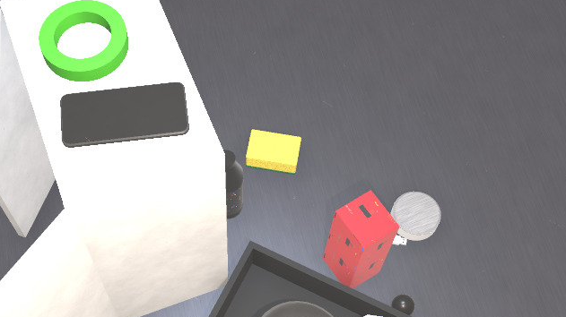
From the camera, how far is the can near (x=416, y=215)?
1436 mm
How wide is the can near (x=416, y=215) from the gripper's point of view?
83 mm
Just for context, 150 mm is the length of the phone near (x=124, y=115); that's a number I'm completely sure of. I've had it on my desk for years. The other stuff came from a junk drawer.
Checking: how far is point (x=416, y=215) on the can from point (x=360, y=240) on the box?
228 mm
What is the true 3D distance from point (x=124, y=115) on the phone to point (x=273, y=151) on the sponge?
481 mm
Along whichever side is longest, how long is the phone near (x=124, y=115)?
150 mm
